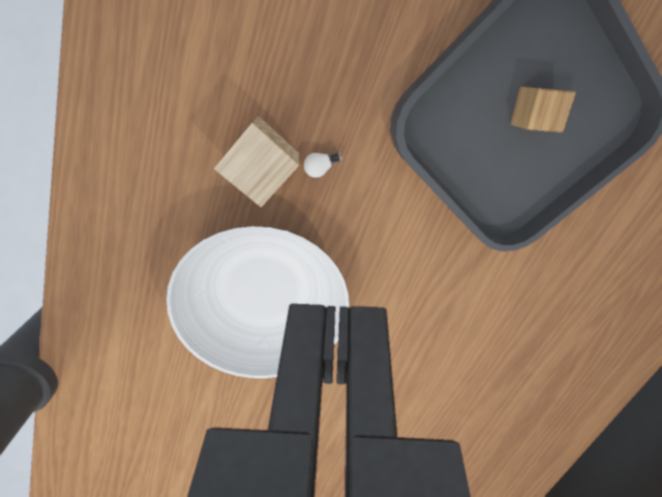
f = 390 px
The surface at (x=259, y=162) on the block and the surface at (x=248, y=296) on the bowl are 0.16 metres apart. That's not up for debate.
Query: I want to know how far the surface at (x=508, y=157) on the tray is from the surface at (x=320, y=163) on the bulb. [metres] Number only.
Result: 0.179
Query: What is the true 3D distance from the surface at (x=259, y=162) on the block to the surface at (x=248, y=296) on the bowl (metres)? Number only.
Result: 0.16
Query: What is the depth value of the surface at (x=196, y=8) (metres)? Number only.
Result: 0.298
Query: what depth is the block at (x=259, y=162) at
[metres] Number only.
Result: 0.305
